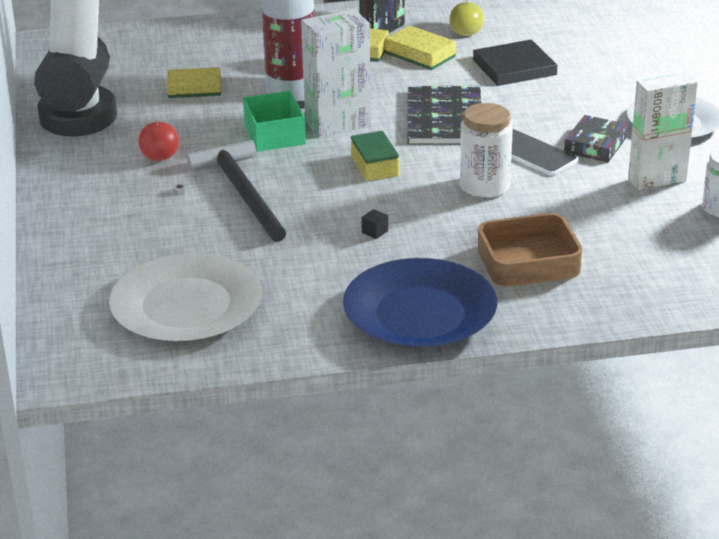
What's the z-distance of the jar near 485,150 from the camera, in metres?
2.5 meters.
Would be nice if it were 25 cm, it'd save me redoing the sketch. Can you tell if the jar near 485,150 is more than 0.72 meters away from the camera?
Yes.
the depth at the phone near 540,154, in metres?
2.65 meters.
